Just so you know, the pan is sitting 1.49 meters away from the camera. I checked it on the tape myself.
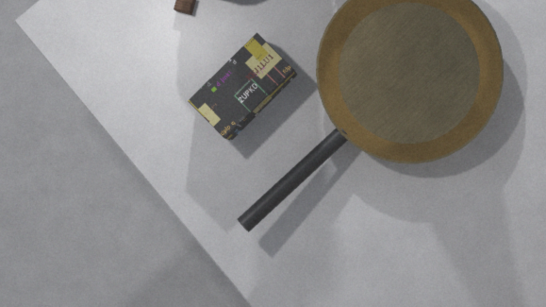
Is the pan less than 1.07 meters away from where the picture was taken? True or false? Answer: false
